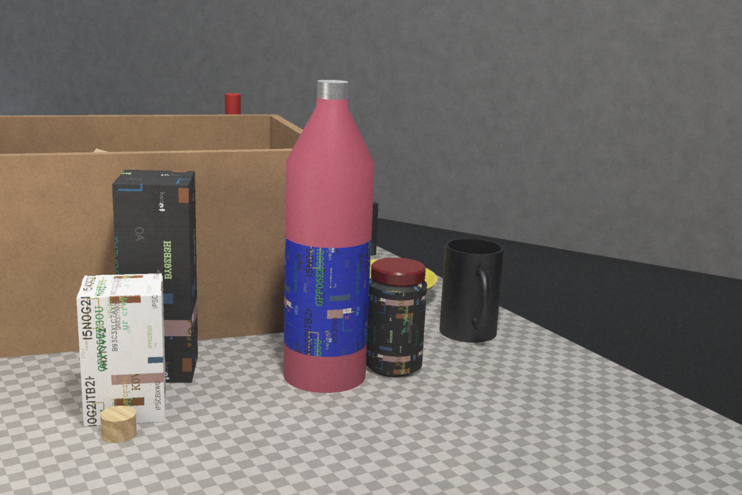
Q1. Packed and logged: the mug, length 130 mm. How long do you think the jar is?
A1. 127 mm end to end.

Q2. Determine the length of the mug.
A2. It's 130 mm long.

